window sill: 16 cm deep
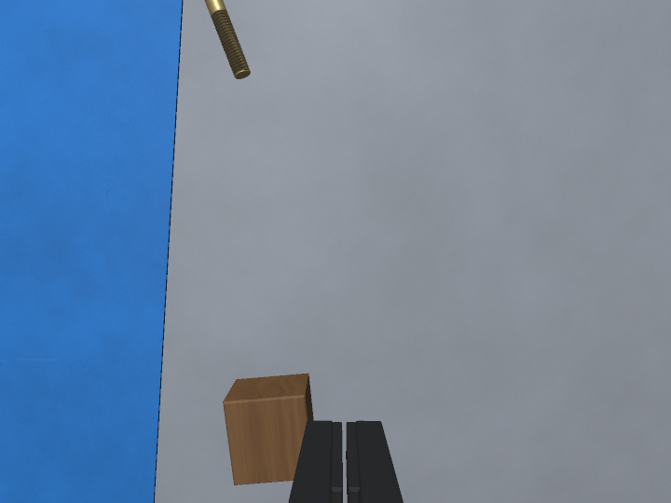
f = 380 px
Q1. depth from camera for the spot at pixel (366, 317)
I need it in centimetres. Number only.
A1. 19.3

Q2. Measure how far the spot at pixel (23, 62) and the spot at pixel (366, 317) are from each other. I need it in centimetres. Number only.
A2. 20.6

